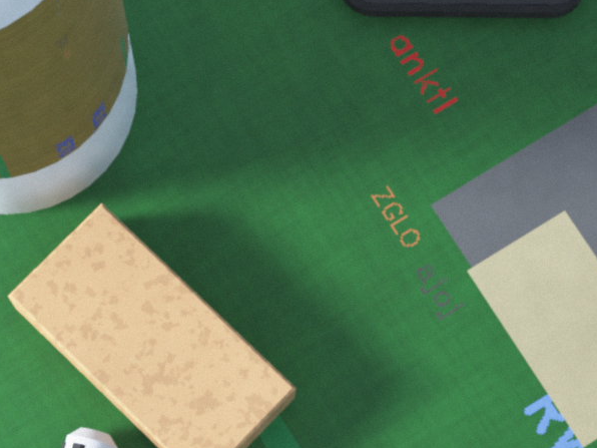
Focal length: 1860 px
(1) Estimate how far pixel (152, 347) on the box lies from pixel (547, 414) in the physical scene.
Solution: 11.6 cm
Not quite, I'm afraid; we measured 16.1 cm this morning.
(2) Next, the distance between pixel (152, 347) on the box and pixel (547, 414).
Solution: 16.1 cm
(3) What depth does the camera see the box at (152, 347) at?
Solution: 72 cm
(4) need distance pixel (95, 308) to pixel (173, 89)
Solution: 10.6 cm
